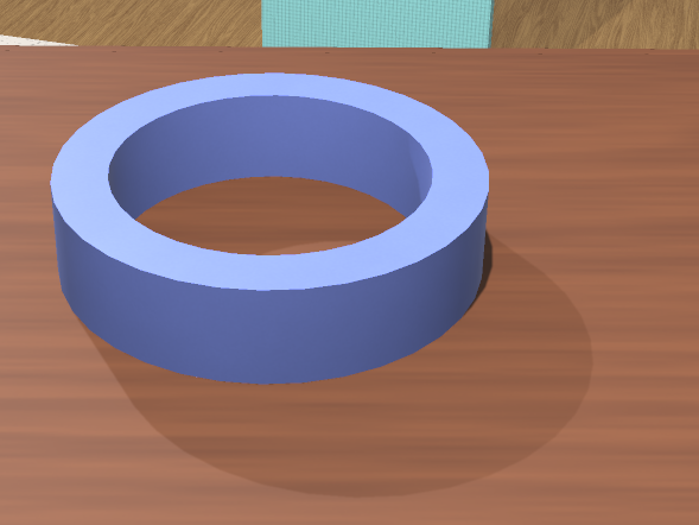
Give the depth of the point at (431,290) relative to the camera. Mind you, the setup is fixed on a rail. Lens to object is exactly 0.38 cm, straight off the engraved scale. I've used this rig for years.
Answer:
I think there's been a mix-up: it looks like 32 cm, not 0.38 cm.
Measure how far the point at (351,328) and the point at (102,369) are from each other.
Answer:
approx. 5.5 cm
